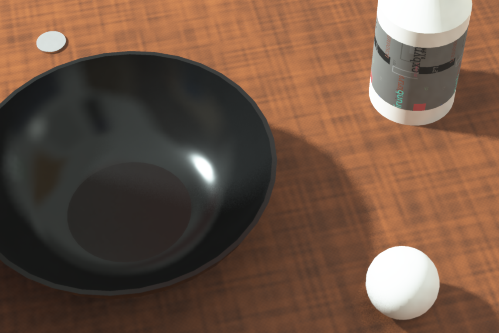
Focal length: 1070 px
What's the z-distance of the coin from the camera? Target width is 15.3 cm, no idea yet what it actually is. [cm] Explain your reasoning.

True span ≈ 2.1 cm
Endpoints: (36, 44), (66, 39)
Span in pixels = √((66 - 36)² + (44 - 39)²) = 30 px
Depth = focal length · true span / span in pixels = 1070 · 2.1 / 30 = 74.9 cm
